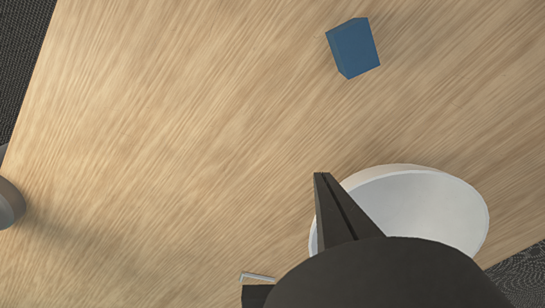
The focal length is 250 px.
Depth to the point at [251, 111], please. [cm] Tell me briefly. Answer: The point at [251, 111] sits 25.4 cm from the camera.
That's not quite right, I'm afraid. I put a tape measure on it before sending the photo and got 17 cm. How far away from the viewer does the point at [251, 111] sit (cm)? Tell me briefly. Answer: The camera is separated from the point at [251, 111] by 17 cm.
